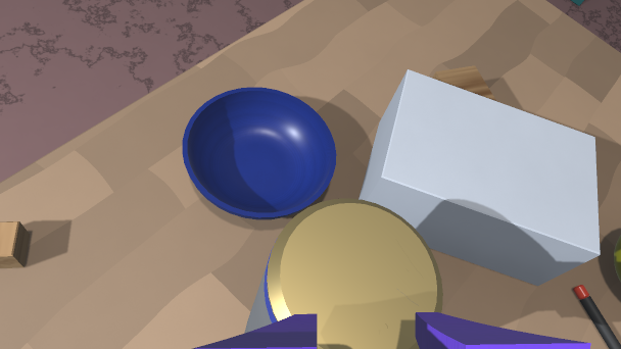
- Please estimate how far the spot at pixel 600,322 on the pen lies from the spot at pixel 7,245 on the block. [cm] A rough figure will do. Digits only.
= 35
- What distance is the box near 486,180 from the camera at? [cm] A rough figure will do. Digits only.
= 28
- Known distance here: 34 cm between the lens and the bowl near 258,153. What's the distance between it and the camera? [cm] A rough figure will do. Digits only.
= 34
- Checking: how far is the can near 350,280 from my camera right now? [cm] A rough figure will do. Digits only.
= 18
